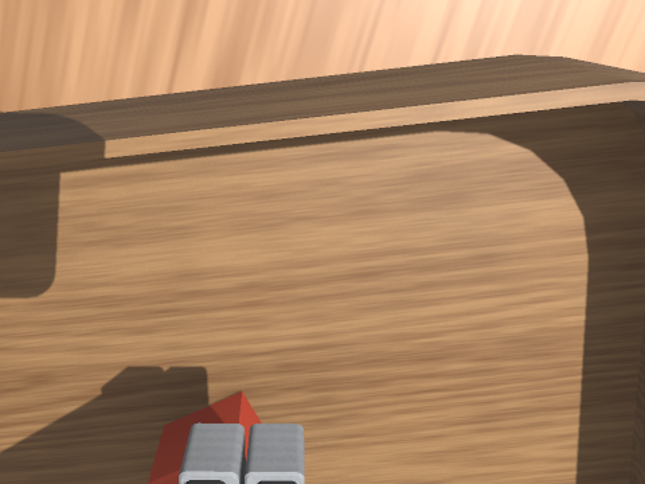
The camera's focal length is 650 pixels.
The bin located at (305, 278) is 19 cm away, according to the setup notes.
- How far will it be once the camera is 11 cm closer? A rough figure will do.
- 8 cm.
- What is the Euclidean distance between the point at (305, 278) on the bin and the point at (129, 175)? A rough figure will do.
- About 6 cm.
